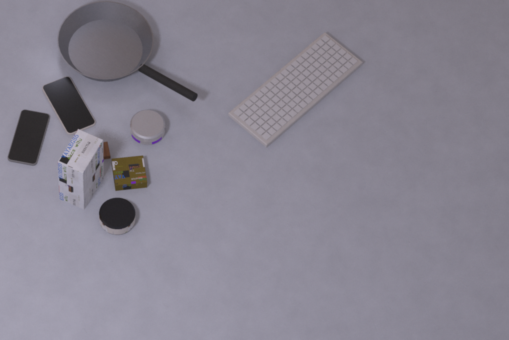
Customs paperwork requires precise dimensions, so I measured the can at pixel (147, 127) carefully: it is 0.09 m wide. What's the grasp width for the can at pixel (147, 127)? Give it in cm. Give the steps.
Physical size ≈ 9.0 cm (your figure)
There's nothing to calculate: the width is 9.0 cm.
